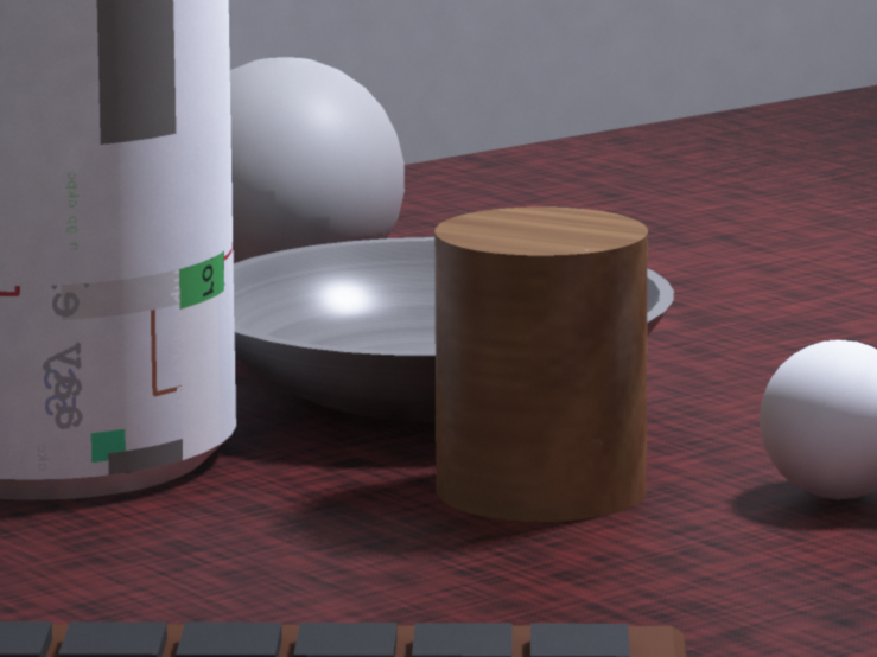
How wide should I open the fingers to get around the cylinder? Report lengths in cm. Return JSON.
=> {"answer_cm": 4.1}
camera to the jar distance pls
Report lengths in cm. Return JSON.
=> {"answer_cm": 74.9}
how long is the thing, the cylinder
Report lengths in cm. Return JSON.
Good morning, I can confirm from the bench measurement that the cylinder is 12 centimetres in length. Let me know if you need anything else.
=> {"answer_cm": 12}
